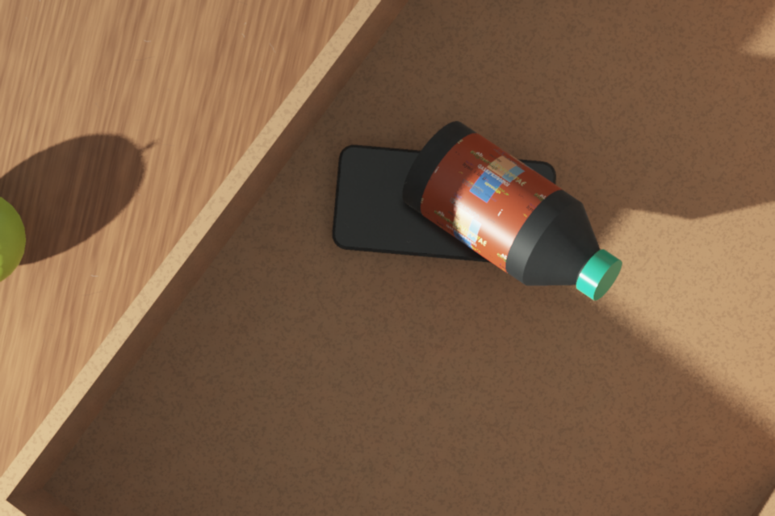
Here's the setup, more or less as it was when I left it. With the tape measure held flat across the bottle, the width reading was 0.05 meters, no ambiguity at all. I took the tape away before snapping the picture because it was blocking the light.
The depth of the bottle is 1.35 meters.
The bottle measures 0.05 meters across.
